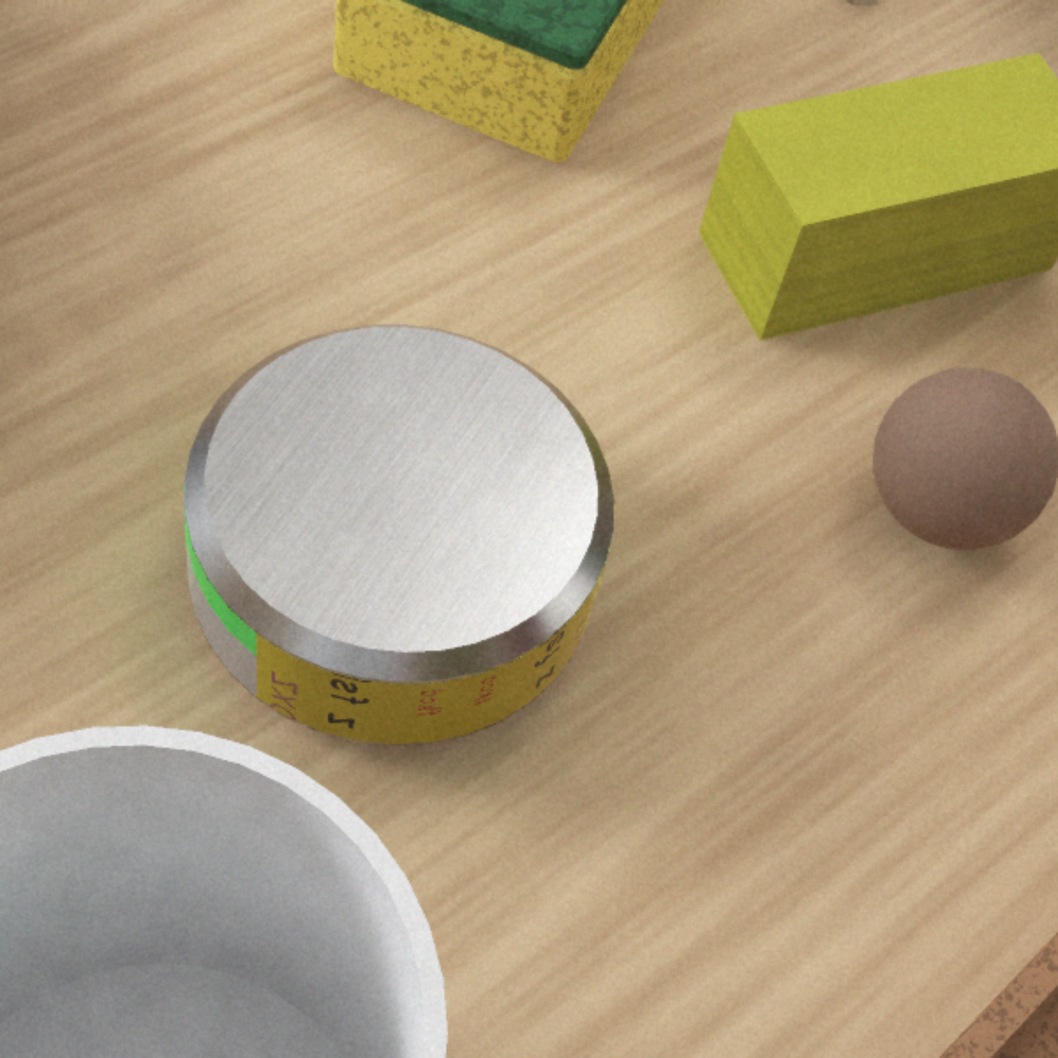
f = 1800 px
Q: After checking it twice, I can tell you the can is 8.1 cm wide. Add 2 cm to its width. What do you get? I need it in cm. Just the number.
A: 10.1
